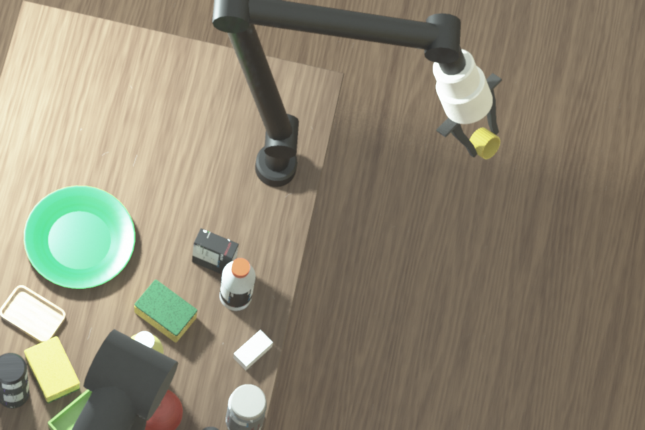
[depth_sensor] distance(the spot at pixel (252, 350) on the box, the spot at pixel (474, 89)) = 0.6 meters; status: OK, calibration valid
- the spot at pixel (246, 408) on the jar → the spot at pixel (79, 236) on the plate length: 0.46 meters
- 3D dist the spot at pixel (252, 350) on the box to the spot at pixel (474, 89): 0.6 meters
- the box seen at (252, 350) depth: 3.66 meters
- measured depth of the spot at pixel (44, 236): 3.72 meters
